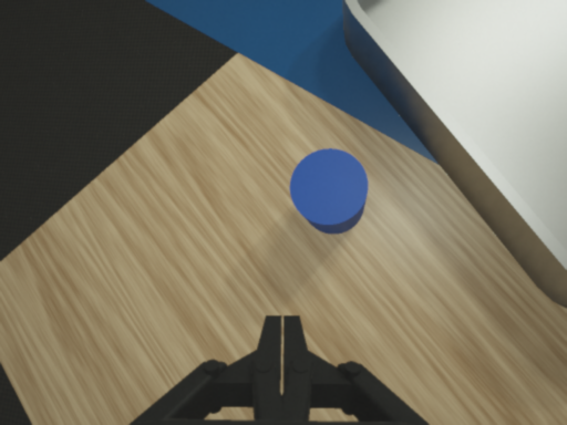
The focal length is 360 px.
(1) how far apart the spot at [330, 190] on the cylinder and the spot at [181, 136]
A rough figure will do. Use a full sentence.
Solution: As the crow flies, the spot at [330, 190] on the cylinder to the spot at [181, 136] is 16 cm.
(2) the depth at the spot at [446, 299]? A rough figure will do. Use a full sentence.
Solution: The camera is separated from the spot at [446, 299] by 25 cm.
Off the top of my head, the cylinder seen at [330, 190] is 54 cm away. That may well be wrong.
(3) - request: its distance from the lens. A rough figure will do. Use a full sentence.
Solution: The range from the camera to the cylinder seen at [330, 190] is 22 cm.
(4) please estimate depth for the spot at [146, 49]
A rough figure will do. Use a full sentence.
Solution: The range from the camera to the spot at [146, 49] is 139 cm.
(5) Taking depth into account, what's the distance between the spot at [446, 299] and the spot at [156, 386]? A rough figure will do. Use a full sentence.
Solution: The 3D distance between the spot at [446, 299] and the spot at [156, 386] comes to 23 cm.
